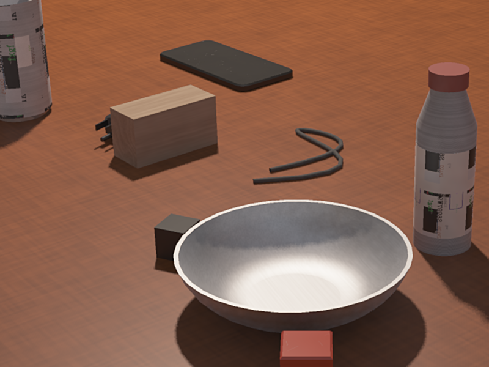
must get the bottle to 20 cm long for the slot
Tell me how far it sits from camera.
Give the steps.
True size ≈ 14.9 cm
Edges: (441, 255), (449, 62)
Size in pixels = √((449 − 441)² + (255 − 62)²) = 193 px
Focal length ≈ 1160 px
Depth = focal length × true size / size in pixels = 1160 × 14.9 / 193 = 89.6 cm
